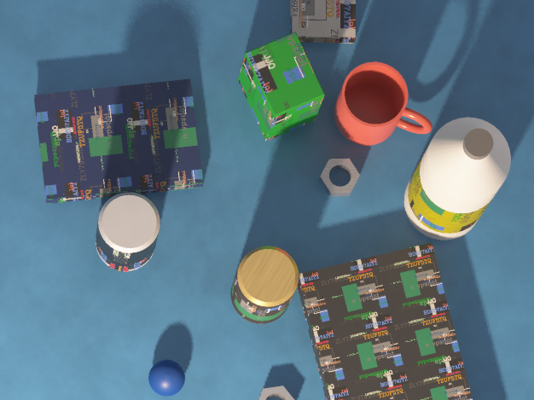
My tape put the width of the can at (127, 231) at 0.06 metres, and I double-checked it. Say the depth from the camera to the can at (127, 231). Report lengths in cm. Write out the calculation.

Real span = 6.0 cm (your figure)
Edges: (97, 226), (157, 236)
Span in pixels = √((157 − 97)² + (236 − 226)²) = 61 px
Focal length ≈ 3700 px
Distance from the camera = focal length × real span / span in pixels = 3700 × 6.0 / 61 = 363.9 cm
